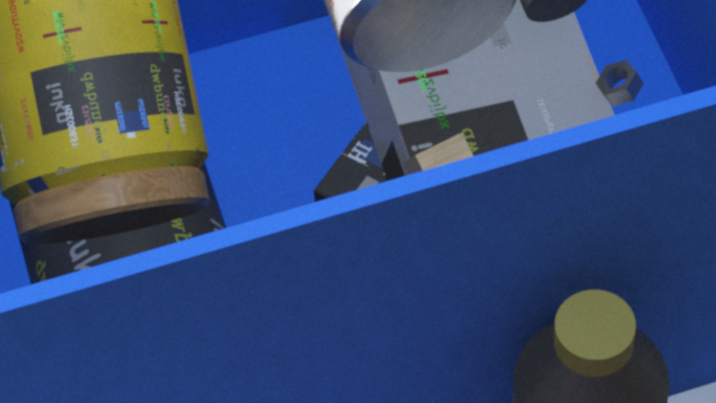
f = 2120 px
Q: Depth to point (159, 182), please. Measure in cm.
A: 81.9 cm.
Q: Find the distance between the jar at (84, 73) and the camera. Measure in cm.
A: 81.3 cm.
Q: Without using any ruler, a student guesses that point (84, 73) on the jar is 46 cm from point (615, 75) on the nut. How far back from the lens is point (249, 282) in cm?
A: 75 cm.
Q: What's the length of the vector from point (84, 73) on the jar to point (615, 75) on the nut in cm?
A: 22.4 cm.
